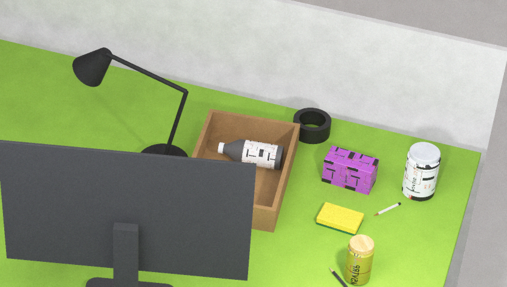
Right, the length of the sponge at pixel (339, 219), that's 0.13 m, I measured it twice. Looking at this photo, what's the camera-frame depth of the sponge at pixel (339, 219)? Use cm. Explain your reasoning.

Real size ≈ 13.0 cm (your figure)
Opposite edges: (319, 212), (360, 225)
Apparent size = sqrt((360 - 319)^2 + (225 - 212)^2) = 43 px
Focal length ≈ 1280 px
Distance from the camera = focal length * real size / apparent size = 1280 * 13.0 / 43 = 387.0 cm
